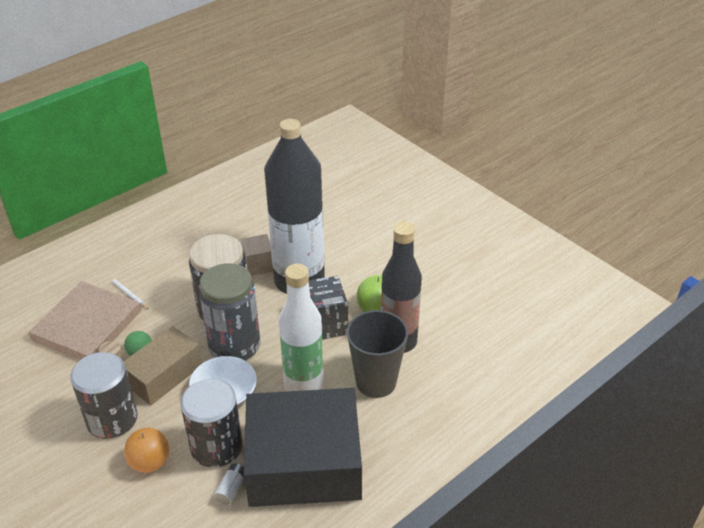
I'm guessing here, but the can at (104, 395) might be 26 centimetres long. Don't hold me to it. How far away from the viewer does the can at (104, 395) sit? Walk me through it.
Actual size ≈ 12.5 cm
Edges: (91, 354), (118, 436)
Apparent size = √((118 − 91)² + (436 − 354)²) = 86 px
Focal length ≈ 860 px
Distance = focal length × actual size / apparent size = 860 × 12.5 / 86 = 125.0 cm
